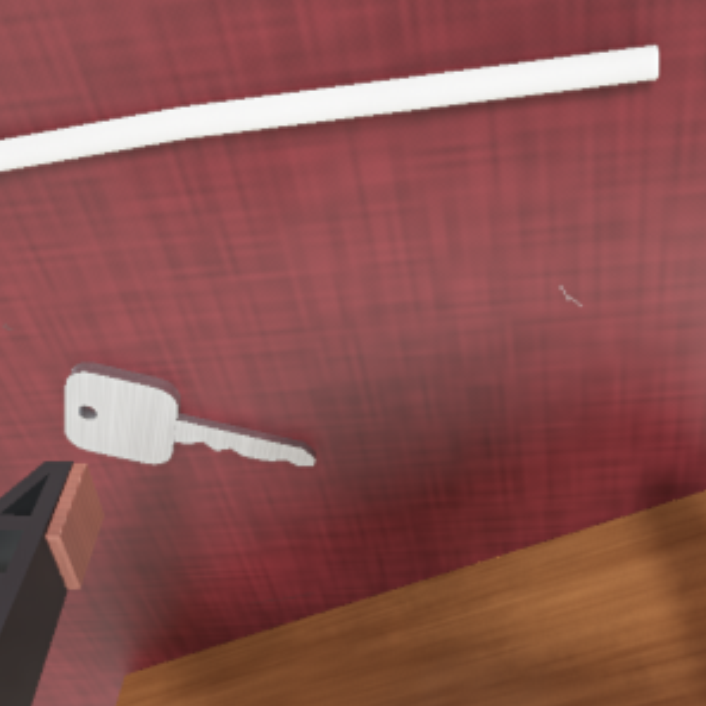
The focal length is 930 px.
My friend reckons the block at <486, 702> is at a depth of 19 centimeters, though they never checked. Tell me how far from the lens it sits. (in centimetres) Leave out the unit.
19.1
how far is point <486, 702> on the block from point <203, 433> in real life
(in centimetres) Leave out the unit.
8.4
